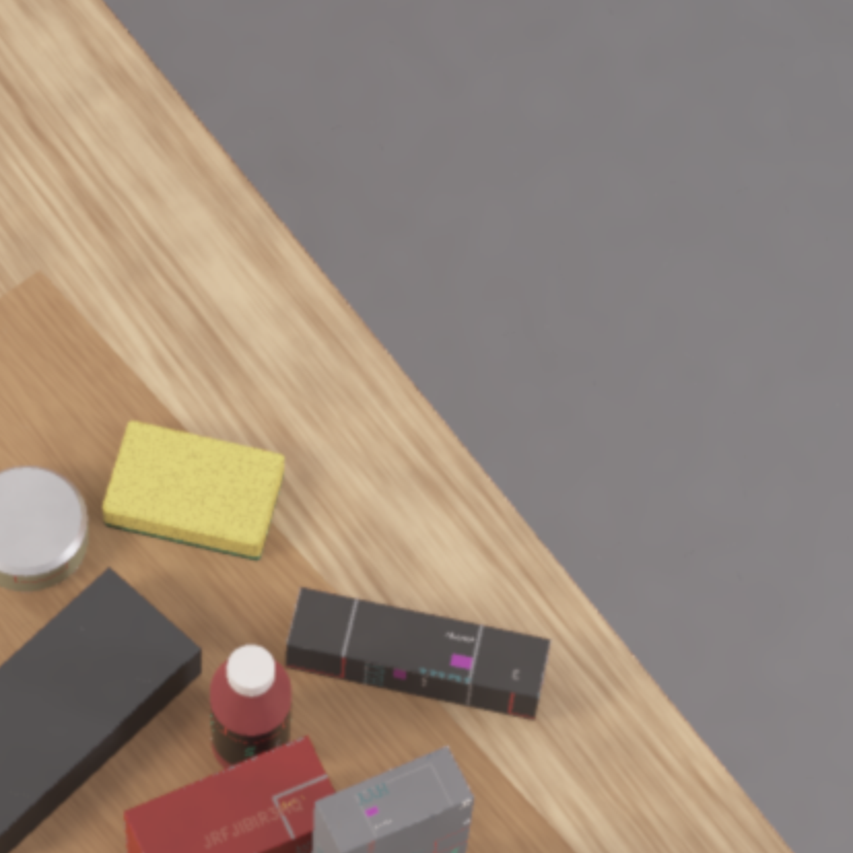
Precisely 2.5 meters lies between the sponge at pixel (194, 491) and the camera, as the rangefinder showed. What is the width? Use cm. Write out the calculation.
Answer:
Distance from the camera = 250.0 cm (your figure)
Edge pixels: (181, 542), (205, 437)
Span in the image = √((205 - 181)² + (542 - 437)²) = 108 px
Focal length ≈ 3550 px
True span = distance from the camera × span in the image / focal length = 250.0 × 108 / 3550 = 7.6 cm
